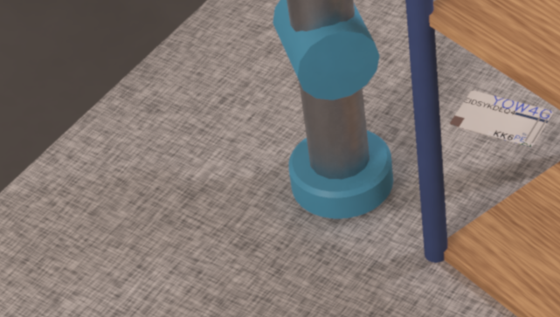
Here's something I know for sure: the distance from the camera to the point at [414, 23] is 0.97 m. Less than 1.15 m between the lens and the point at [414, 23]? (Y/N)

Y

